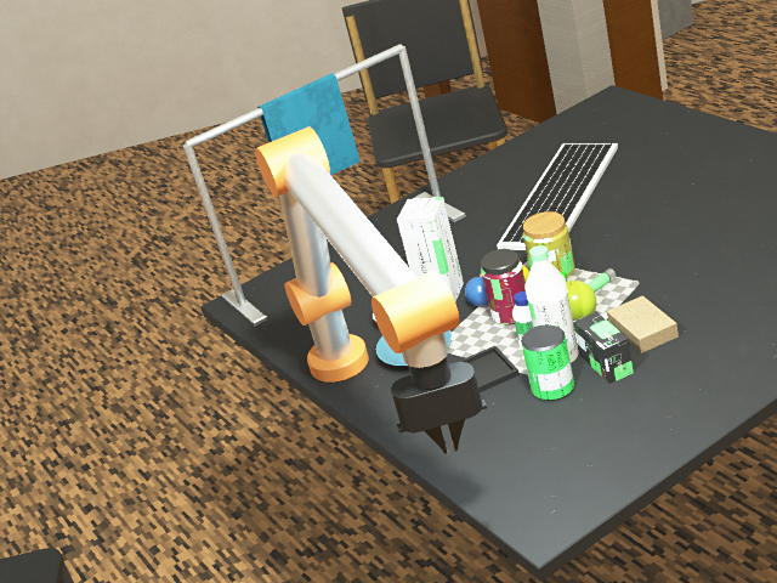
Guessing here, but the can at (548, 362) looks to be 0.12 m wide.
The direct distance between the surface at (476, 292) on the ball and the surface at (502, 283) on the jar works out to 0.1 m.
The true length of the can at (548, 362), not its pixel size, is 0.12 m.
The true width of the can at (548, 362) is 0.07 m.
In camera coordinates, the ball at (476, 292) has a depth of 2.35 m.
